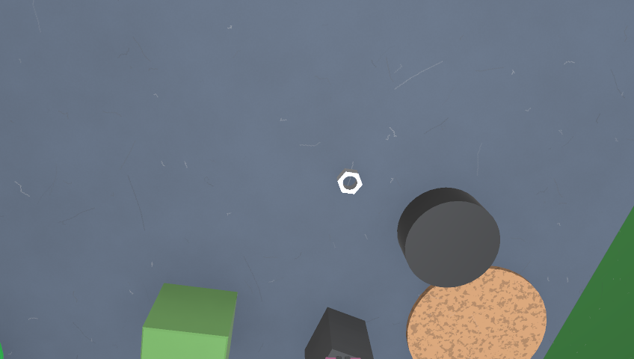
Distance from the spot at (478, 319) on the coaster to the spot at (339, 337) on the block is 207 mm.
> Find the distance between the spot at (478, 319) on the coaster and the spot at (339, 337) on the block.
207 mm
